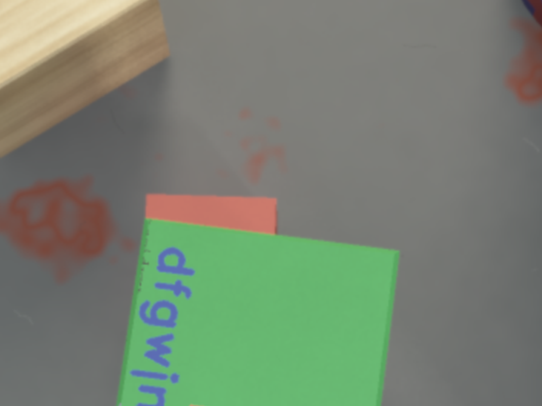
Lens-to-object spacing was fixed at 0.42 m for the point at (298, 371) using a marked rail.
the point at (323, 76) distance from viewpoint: 0.675 m
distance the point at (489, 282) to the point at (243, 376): 0.252 m
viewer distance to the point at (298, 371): 0.42 m
